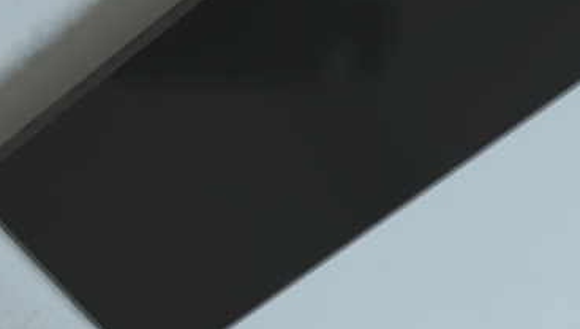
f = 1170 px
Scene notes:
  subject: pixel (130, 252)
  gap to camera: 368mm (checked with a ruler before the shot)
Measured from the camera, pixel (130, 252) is 368mm away.
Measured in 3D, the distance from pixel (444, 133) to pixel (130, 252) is 104mm.
